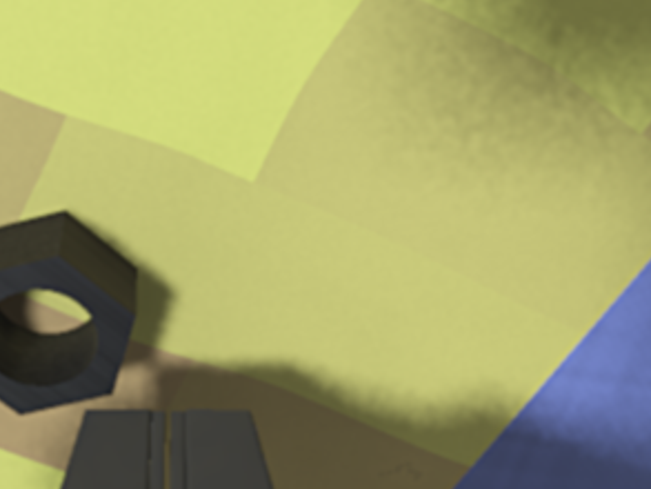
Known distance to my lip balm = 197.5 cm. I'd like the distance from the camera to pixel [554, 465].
14.6 cm

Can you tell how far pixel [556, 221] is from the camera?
12.5 cm

